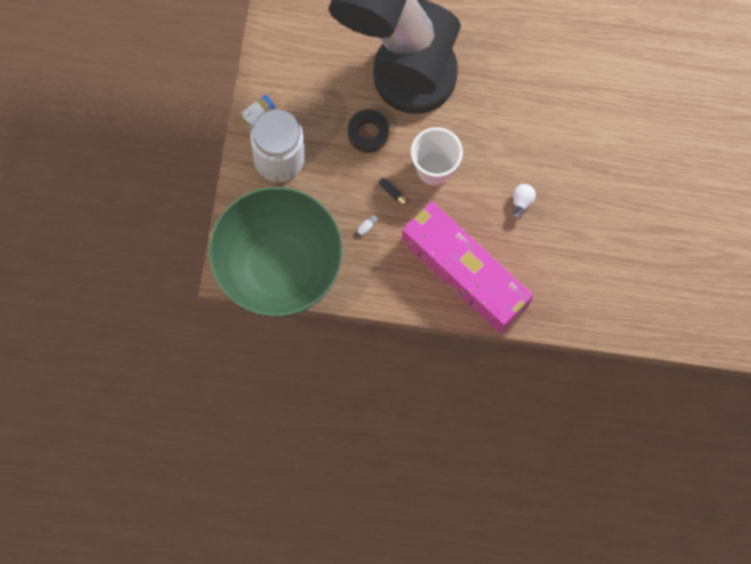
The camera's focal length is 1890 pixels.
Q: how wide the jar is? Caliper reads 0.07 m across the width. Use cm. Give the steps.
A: Real size = 7.0 cm (given)
So the width is 7.0 cm.
